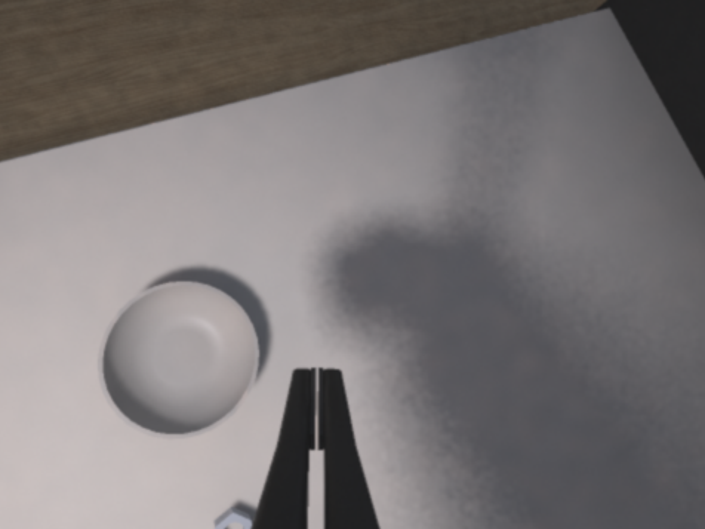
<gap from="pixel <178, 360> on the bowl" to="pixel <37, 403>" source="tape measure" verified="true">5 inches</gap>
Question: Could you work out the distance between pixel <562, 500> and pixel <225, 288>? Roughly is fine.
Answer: Roughly 19 inches

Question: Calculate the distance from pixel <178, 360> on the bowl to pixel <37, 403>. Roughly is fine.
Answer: 5 inches

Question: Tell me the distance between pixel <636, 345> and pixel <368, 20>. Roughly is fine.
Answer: Roughly 77 inches

